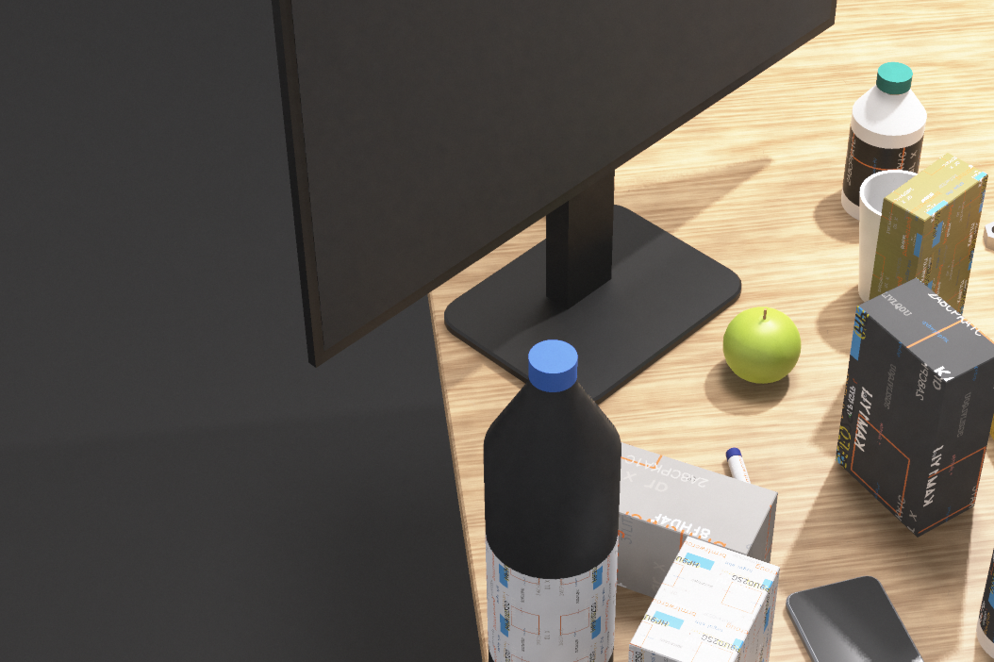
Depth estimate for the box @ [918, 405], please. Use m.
1.5 m
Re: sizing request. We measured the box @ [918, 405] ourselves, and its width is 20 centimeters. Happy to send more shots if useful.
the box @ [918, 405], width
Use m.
0.2 m
